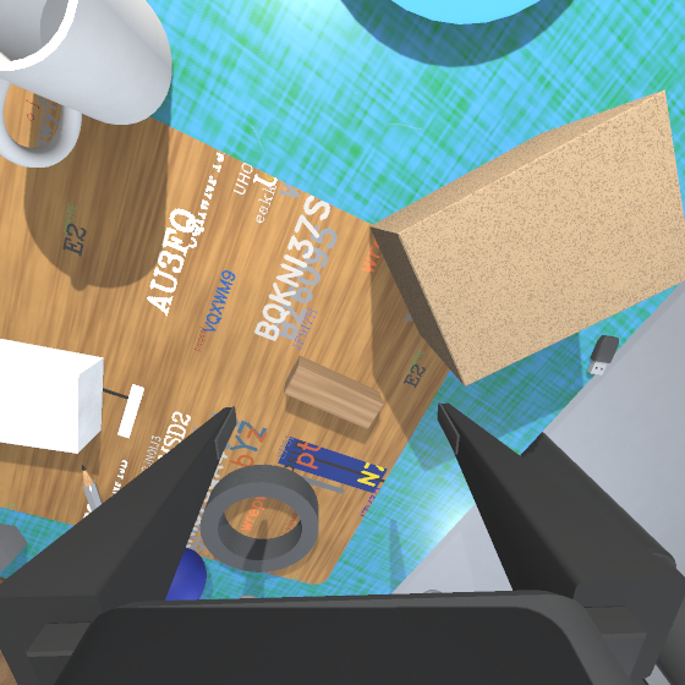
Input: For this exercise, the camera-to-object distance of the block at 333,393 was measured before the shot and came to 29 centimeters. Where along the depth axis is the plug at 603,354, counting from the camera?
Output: 31.5 centimeters
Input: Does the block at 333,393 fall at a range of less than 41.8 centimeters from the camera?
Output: yes
